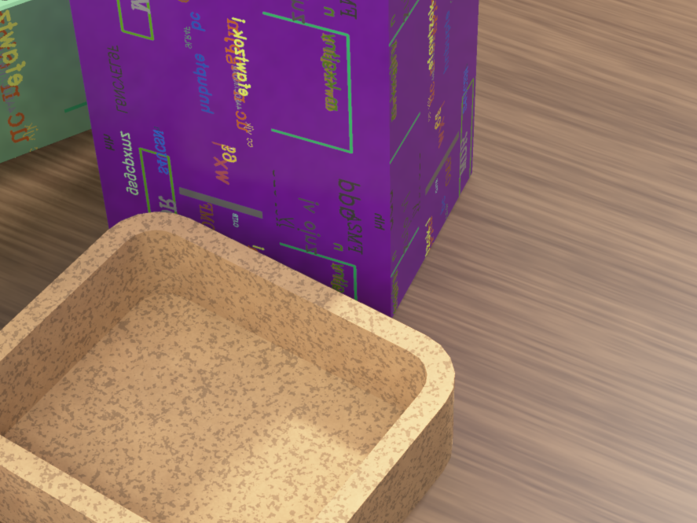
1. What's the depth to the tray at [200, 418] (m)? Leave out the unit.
0.494
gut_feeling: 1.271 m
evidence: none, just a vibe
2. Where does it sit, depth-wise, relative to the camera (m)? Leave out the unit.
0.494
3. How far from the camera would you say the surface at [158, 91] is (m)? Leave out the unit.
0.492
